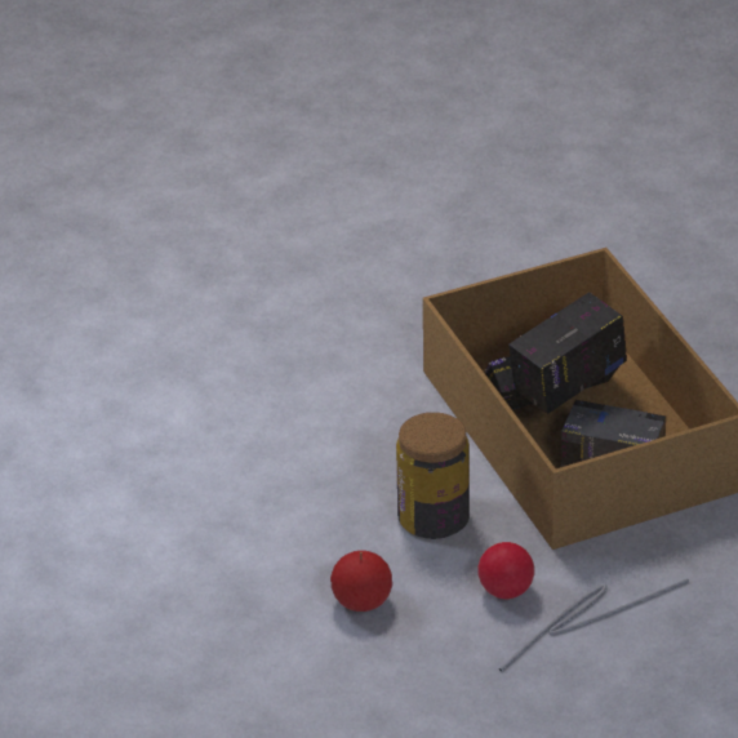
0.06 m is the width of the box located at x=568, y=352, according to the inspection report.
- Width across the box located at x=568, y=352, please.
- 0.06 m.
